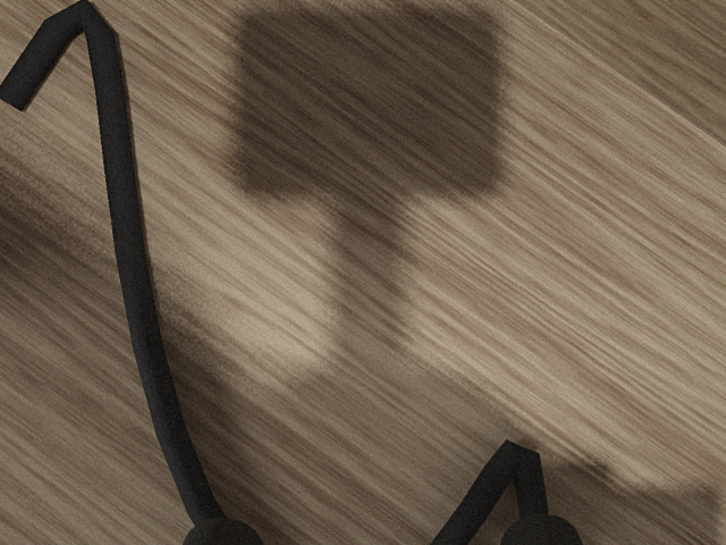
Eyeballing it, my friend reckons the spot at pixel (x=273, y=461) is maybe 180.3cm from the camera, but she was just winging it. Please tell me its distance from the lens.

About 13.7cm.

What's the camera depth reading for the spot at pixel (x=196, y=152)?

About 14.3cm.

